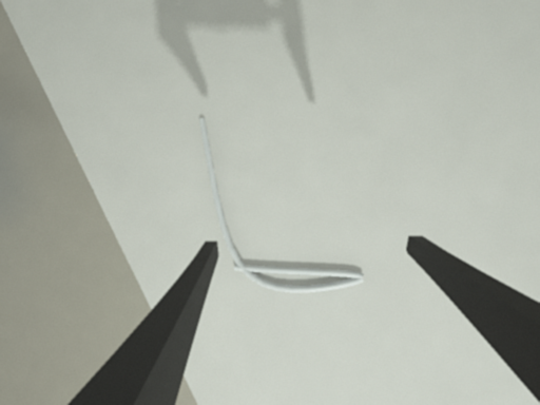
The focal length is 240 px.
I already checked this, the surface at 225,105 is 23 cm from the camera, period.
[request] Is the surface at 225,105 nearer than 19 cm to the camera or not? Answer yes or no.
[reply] no
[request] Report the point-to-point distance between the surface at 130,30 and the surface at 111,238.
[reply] 88.1 cm
